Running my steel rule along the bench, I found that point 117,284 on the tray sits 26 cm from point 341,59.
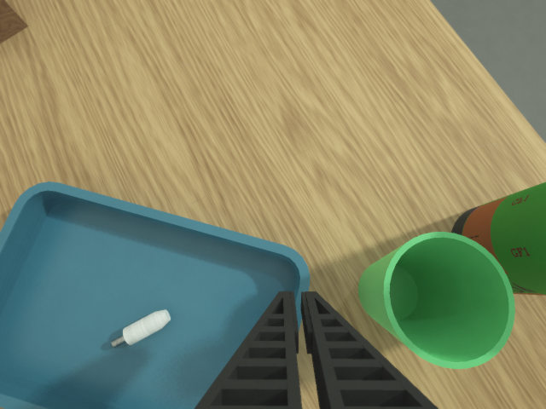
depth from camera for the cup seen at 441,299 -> The depth is 19.9 cm.
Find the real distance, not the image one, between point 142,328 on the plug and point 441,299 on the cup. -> It comes to 19.5 cm.
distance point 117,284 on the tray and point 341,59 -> I'll go with the given 26 cm.
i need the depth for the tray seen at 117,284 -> Depth: 22.2 cm.
